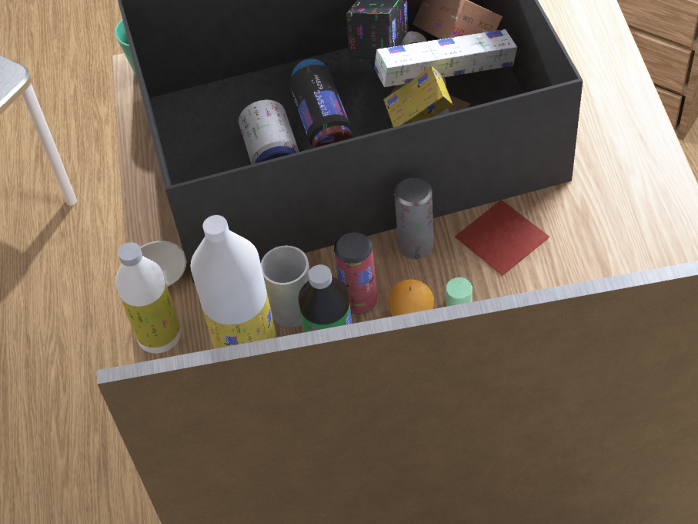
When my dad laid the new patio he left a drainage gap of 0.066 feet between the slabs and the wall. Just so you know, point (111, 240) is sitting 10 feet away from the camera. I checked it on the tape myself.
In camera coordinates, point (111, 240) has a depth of 10 feet.
